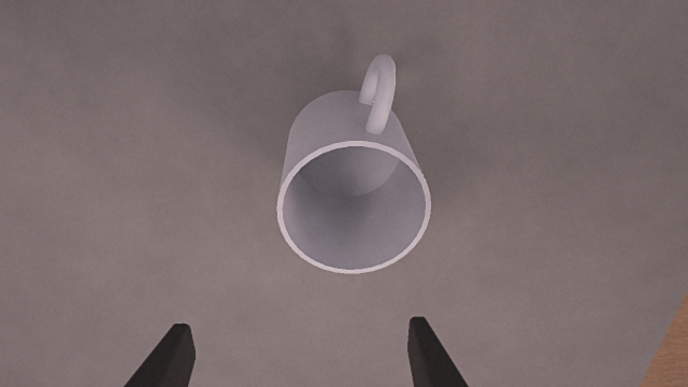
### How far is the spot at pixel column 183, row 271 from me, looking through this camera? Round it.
about 39 centimeters

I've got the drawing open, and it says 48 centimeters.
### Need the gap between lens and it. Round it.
48 centimeters

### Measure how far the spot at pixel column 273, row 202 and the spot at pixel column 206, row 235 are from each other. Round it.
about 8 centimeters

